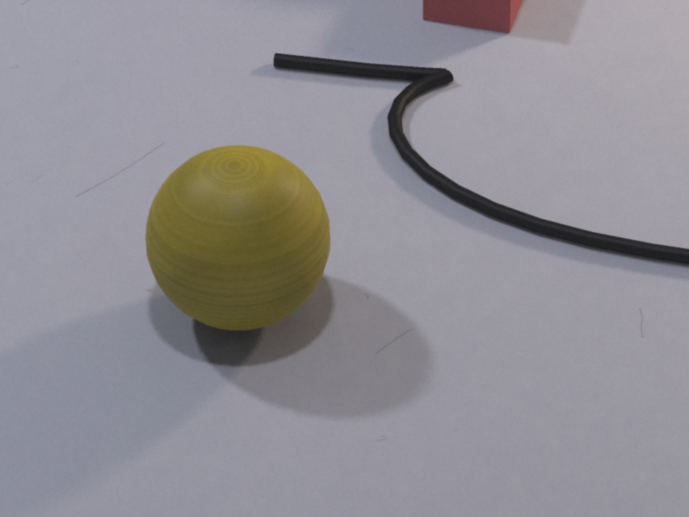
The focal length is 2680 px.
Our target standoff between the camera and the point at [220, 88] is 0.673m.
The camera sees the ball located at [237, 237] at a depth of 1.022m.
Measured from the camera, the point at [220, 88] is 1.194m away.
